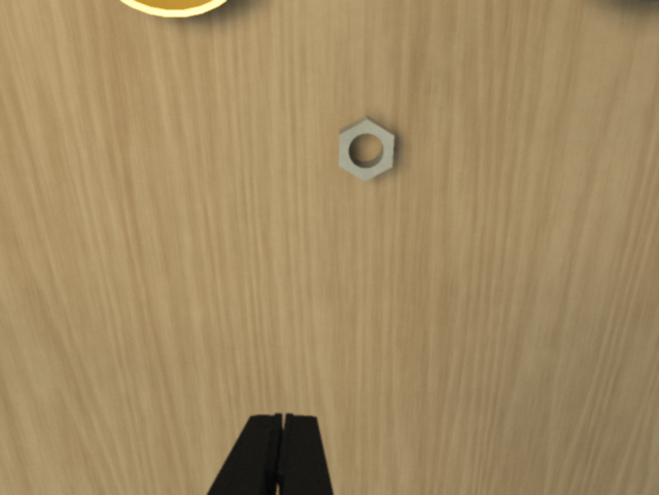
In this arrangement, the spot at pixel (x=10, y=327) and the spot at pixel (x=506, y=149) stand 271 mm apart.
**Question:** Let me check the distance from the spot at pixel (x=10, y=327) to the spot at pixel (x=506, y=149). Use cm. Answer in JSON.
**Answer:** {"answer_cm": 27.1}

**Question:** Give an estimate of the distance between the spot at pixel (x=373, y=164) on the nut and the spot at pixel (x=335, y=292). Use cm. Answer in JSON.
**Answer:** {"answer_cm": 7.2}

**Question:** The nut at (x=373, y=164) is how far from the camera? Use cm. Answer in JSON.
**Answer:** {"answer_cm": 22.9}

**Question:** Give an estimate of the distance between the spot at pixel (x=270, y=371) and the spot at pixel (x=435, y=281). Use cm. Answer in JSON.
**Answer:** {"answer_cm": 10.4}

